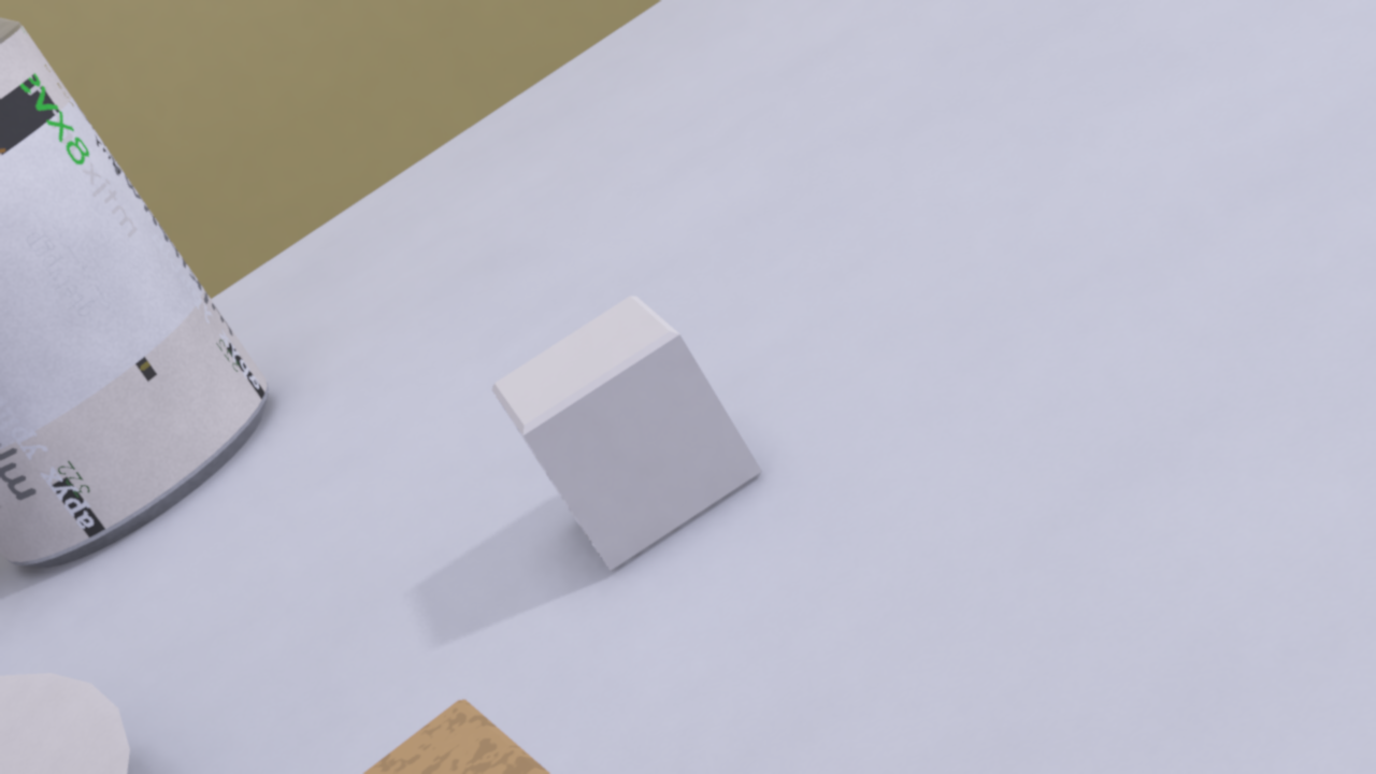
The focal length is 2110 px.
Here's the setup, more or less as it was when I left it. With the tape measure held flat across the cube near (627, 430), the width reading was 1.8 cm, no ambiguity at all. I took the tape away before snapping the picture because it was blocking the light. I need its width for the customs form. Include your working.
Physical size = 1.8 cm, as given
No estimate is needed, so the answer is 1.8 cm.
